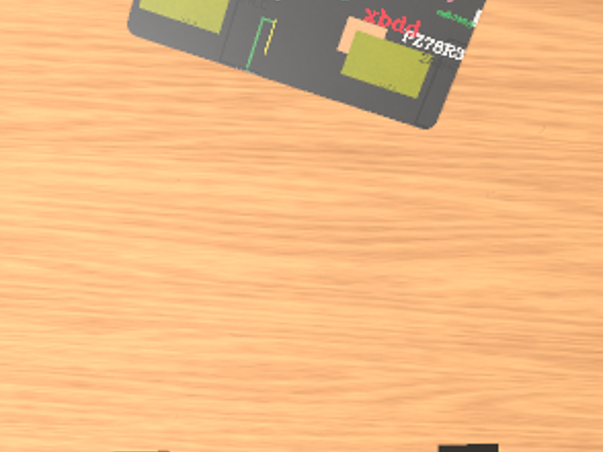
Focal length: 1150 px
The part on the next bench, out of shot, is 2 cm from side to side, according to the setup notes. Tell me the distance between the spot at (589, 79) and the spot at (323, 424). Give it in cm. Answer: The distance from the spot at (589, 79) to the spot at (323, 424) is 14.1 cm.
